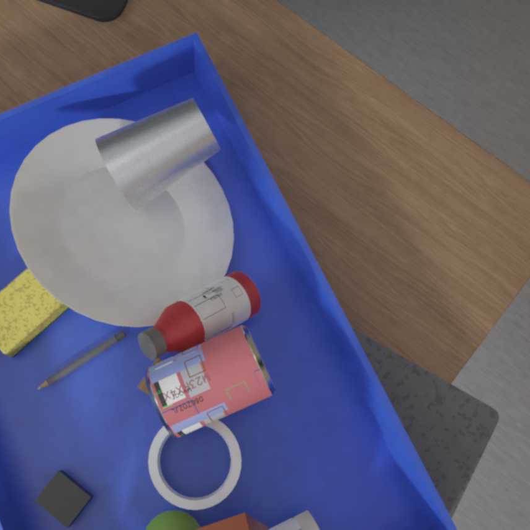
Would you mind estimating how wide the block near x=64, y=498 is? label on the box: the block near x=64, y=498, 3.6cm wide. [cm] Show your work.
True span = 3.6 cm (your figure)
So the width is 3.6 cm.
